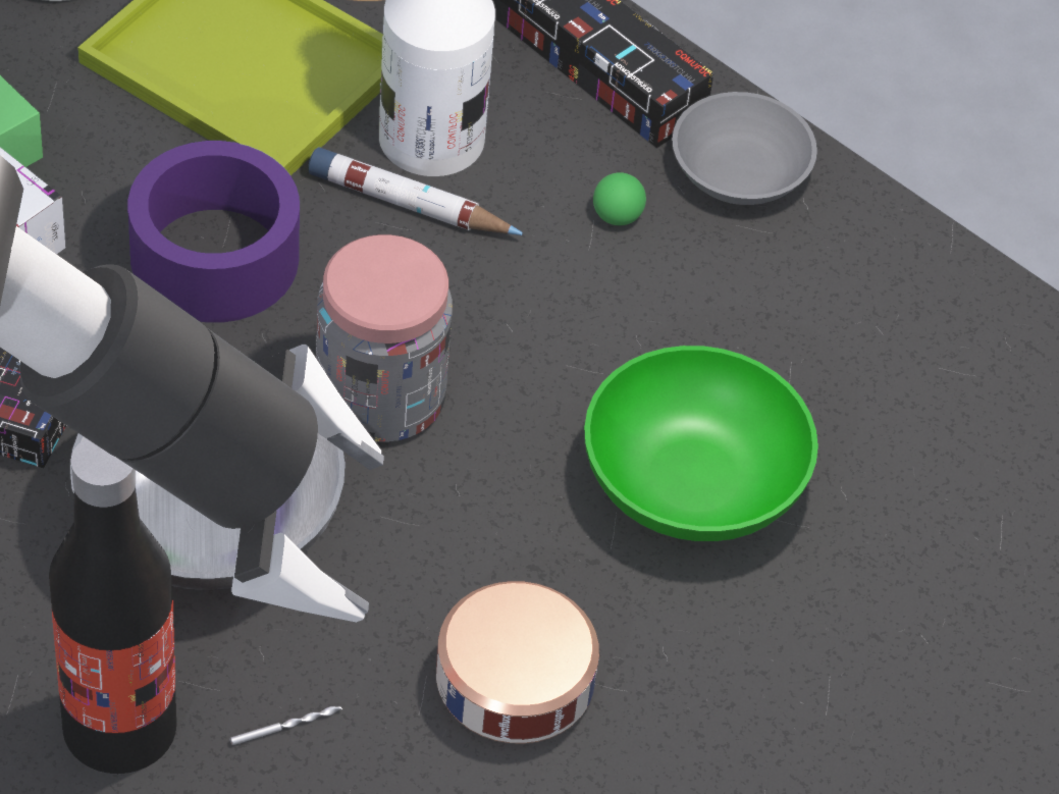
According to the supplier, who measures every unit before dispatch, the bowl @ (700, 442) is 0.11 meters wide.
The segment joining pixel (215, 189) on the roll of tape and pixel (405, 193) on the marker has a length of 0.1 meters.
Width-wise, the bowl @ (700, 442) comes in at 0.11 meters.
